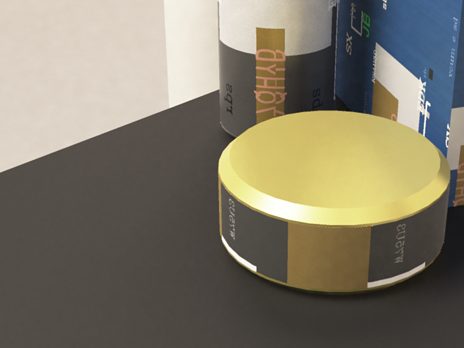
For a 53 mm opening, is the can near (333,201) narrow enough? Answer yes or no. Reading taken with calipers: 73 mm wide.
no

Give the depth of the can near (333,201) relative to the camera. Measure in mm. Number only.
303

